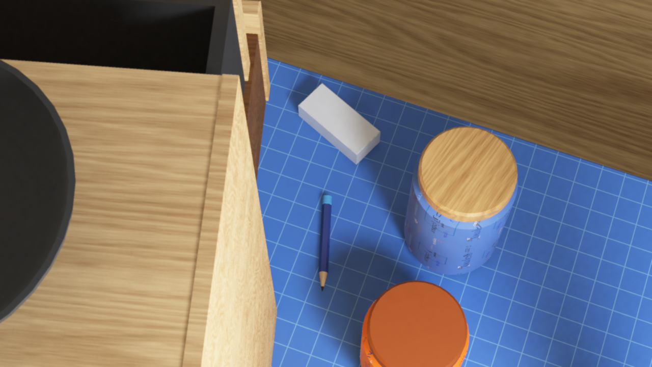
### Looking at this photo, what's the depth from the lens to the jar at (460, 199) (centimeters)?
about 81.7 cm

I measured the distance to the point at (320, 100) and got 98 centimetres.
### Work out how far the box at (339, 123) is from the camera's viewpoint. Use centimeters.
about 97.1 cm

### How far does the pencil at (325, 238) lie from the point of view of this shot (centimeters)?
about 94.5 cm

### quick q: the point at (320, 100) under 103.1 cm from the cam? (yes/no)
yes

